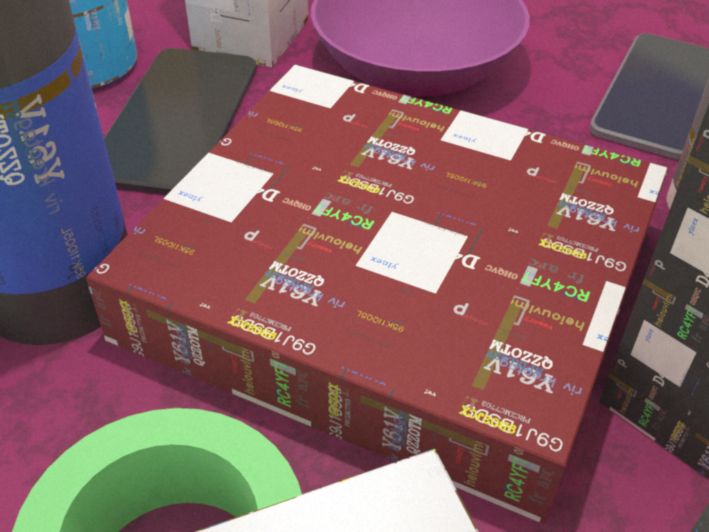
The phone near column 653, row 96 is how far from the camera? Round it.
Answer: 24 inches
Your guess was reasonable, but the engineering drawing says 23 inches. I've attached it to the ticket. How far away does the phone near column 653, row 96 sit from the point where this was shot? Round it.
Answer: 23 inches
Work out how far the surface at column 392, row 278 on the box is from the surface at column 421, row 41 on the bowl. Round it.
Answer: 12 inches
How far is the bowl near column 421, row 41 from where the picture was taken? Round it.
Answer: 25 inches
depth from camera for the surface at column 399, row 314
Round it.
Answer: 15 inches
